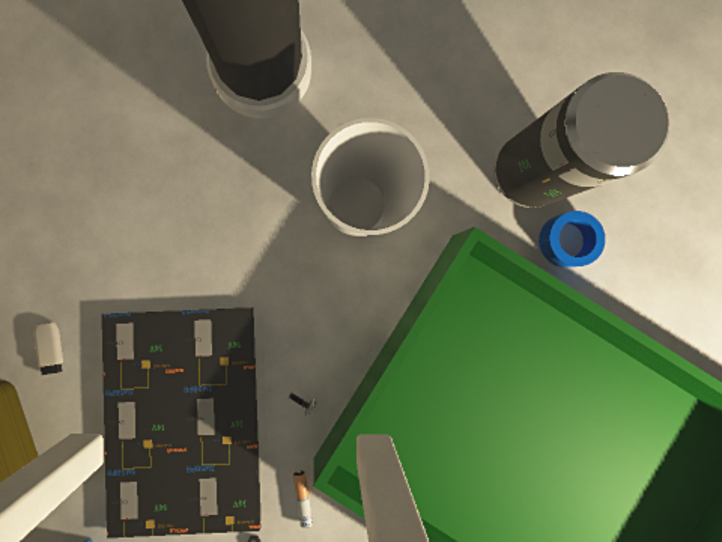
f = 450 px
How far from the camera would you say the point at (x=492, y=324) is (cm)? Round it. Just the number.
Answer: 40
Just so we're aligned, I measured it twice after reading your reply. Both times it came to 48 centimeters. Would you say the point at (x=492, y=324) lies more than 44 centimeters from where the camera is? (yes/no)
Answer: yes
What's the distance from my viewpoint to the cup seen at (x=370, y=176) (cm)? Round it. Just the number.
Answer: 46
